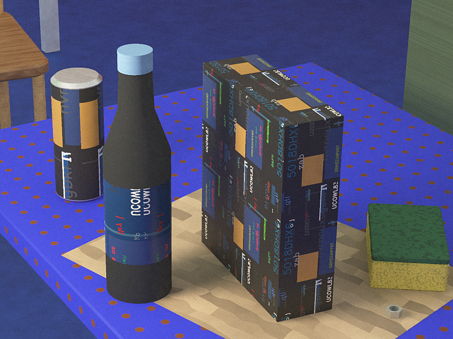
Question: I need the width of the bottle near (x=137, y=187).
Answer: ~59 millimetres.

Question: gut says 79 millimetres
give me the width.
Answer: ~59 millimetres.

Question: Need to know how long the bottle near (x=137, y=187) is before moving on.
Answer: ~236 millimetres.

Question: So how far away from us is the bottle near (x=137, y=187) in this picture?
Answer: ~1069 millimetres.

